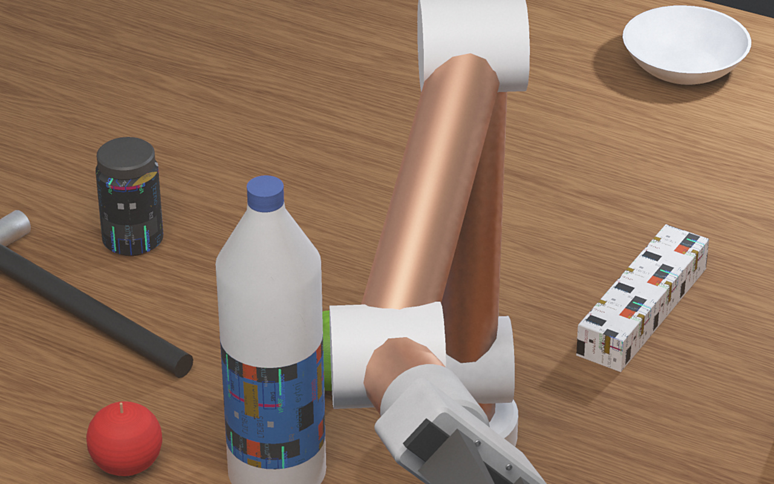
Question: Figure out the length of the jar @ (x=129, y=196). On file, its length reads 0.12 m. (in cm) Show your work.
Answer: Physical span: about 12.0 cm (your figure)
Answer: 12.0 cm
